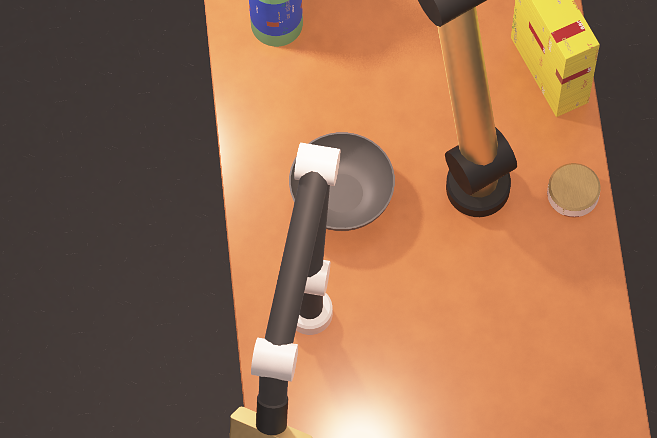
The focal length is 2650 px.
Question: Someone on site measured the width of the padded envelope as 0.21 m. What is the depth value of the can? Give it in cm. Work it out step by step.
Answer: True span: about 8.4 cm
Edge pixels: (548, 184), (599, 195)
Span in the image = sqrt((599 - 548)^2 + (195 - 184)^2) = 52 px
Depth = focal length * true span / span in the image = 2650 * 8.4 / 52 = 428.1 cm
